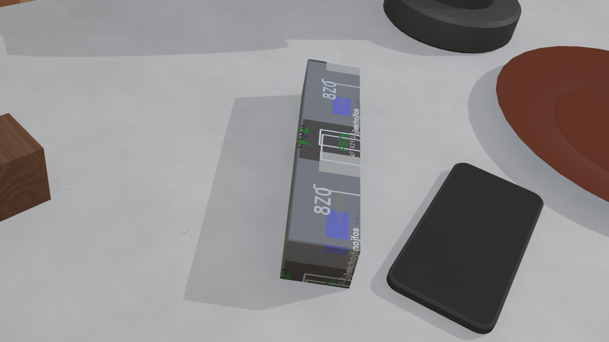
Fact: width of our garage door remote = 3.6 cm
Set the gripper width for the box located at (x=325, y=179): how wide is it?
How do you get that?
Distance ≈ 42.5 cm
Edge pixels: (293, 169), (359, 177)
Size in the image = √((359 - 293)² + (177 - 169)²) = 66 px
Focal length ≈ 650 px
Real size = distance · size in the image / focal length = 42.5 · 66 / 650 = 4.3 cm
